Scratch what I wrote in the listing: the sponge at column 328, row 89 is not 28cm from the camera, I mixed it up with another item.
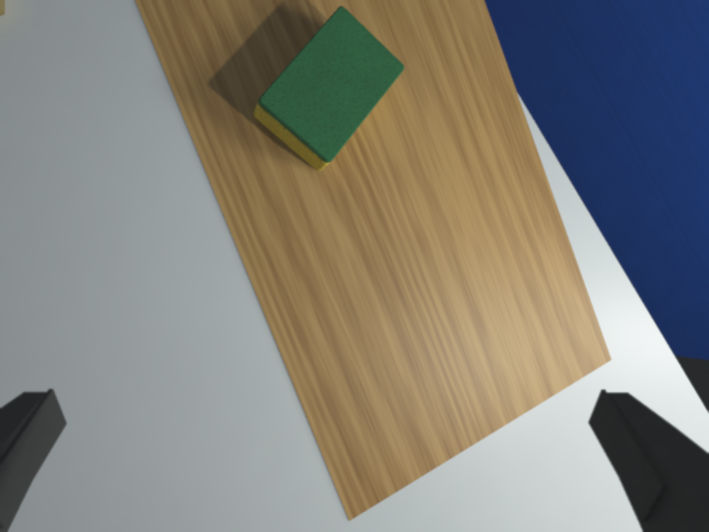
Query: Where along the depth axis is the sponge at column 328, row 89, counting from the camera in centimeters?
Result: 34cm
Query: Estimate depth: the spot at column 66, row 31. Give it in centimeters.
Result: 32cm
